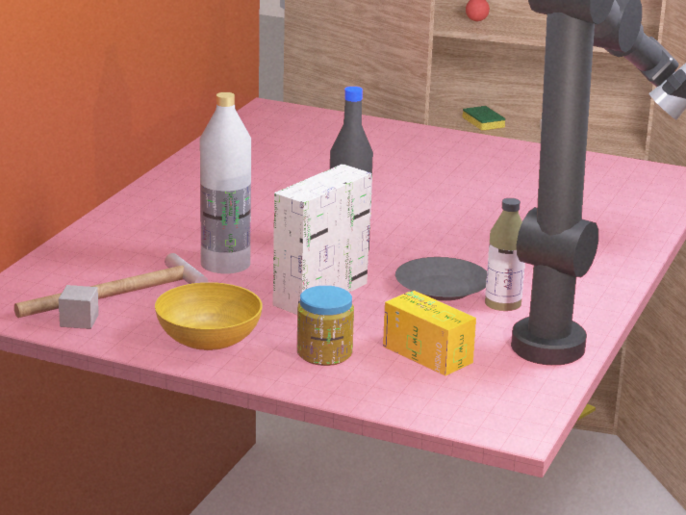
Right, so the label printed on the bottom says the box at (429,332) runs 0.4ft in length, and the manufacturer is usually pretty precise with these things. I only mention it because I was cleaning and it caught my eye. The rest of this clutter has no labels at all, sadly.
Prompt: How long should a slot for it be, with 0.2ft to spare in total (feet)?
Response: 0.6

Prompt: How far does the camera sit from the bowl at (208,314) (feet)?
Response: 7.2

